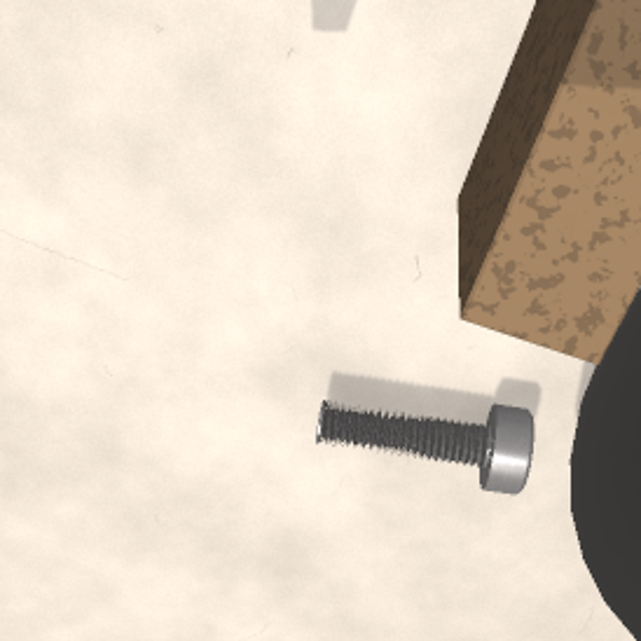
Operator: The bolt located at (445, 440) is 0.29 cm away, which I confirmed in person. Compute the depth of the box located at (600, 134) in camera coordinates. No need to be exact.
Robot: Looks like 0.17 meters.
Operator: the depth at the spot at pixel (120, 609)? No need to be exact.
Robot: Close to 0.38 meters.
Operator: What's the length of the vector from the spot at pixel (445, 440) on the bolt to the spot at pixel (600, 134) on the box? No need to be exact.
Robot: Approximately 0.14 meters.
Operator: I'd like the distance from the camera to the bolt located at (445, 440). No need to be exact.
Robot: 0.29 cm can't be right. It looks like about 0.29 meters.
